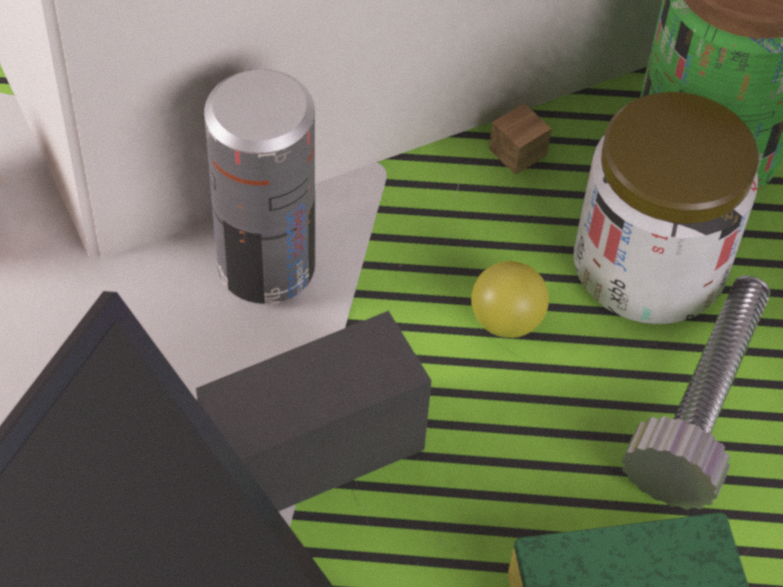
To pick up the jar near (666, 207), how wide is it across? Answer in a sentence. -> The jar near (666, 207) measures 0.08 m across.
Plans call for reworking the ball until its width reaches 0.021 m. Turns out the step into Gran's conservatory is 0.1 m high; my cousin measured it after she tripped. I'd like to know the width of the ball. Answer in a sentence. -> The ball has a width of 0.039 m.
